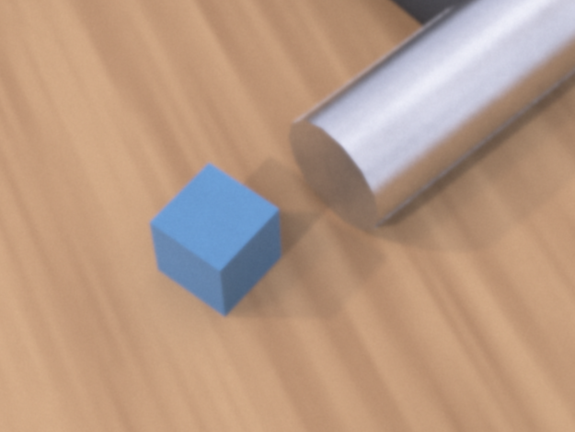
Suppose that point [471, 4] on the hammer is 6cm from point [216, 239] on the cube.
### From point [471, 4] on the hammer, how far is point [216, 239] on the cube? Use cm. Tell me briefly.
Using the given value, 6cm.

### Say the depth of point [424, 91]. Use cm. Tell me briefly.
The camera is 25cm from point [424, 91].

